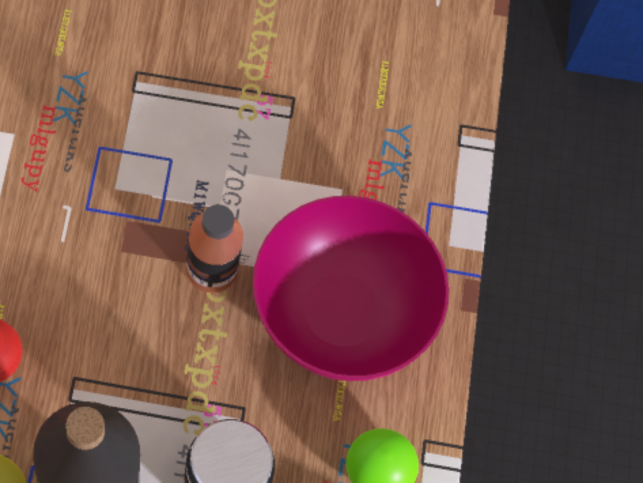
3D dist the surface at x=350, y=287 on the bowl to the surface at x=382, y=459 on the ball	0.2 m
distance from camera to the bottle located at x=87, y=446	1.39 m
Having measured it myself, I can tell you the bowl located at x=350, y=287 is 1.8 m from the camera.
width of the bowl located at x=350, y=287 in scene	0.19 m
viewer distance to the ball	1.66 m
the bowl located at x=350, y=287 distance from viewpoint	1.8 m
